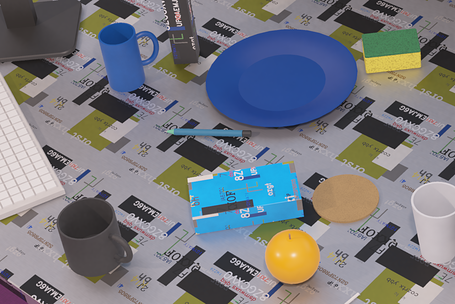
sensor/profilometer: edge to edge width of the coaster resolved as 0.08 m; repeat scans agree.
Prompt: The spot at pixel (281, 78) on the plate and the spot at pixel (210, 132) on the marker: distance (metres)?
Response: 0.14

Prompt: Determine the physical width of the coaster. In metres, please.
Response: 0.08

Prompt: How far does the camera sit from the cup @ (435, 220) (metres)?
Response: 1.44

